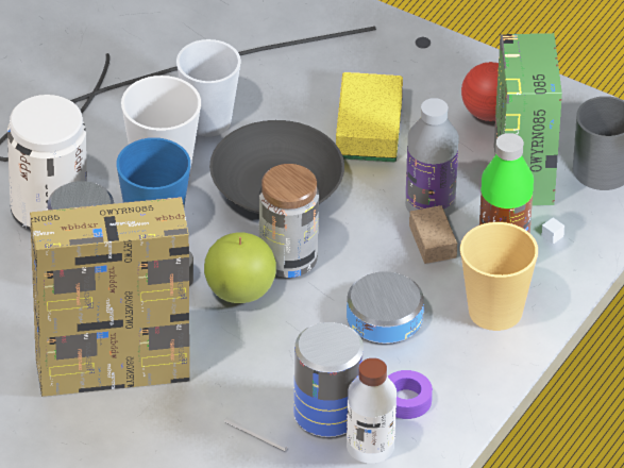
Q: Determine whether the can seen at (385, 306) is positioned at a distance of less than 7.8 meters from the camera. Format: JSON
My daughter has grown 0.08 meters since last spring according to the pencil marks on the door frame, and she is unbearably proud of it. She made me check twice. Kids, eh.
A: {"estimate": true}
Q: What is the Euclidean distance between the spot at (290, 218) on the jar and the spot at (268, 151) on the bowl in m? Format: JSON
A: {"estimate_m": 0.22}
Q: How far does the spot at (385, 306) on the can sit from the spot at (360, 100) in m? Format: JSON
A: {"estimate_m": 0.33}
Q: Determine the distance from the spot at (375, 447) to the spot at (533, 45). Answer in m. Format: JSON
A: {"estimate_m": 0.53}
